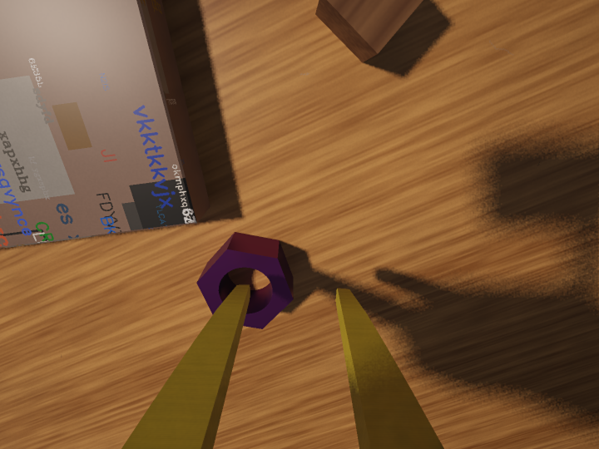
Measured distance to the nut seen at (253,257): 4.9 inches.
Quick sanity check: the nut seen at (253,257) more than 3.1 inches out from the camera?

Yes.

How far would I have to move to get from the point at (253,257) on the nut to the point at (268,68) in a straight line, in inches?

2.8

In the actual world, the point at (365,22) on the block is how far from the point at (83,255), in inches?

5.6

